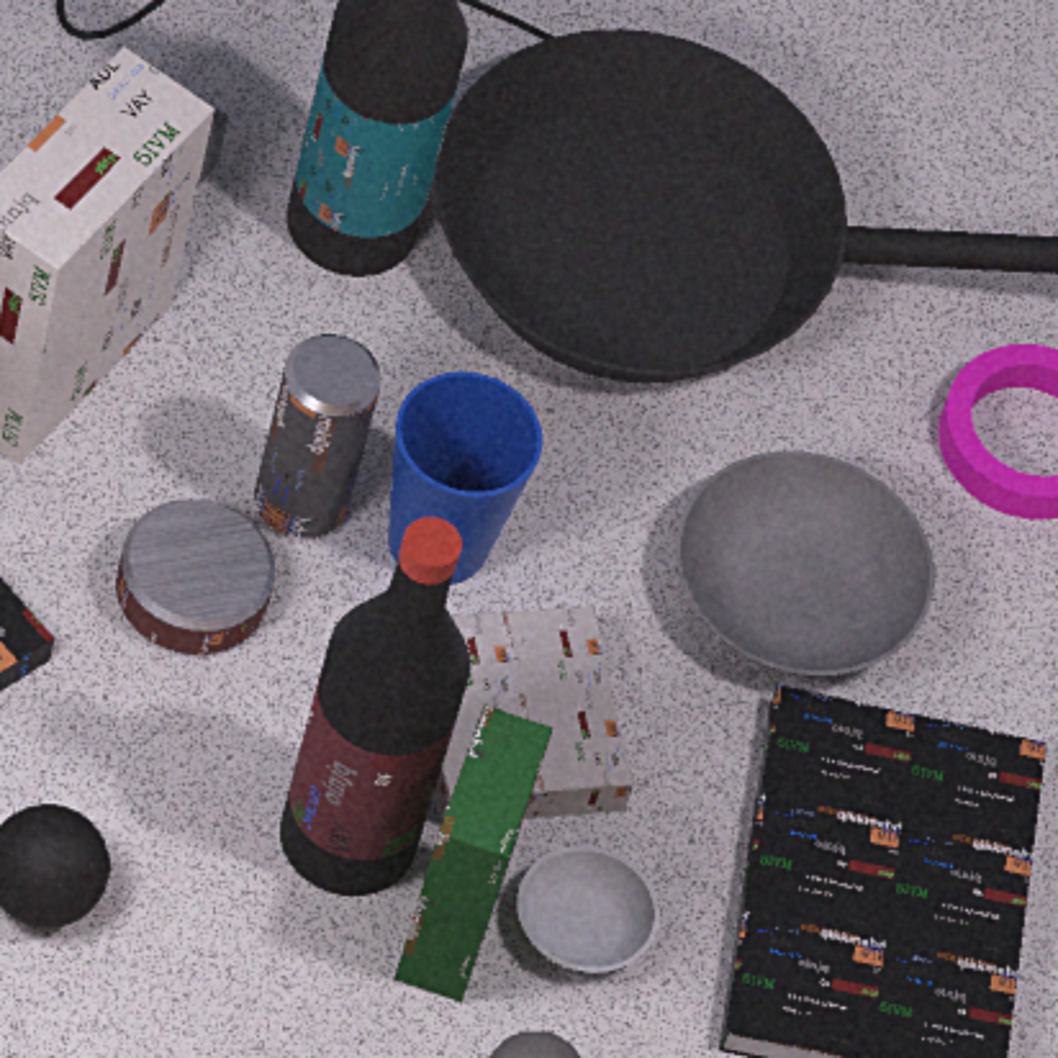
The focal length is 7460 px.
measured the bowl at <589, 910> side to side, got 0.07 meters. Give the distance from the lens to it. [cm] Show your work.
Physical size: about 7.0 cm (given)
Edges: (539, 860), (635, 956)
Apparent size = sqrt((635 - 539)^2 + (956 - 860)^2) = 136 px
Depth = focal length * physical size / apparent size = 7460 * 7.0 / 136 = 384.0 cm
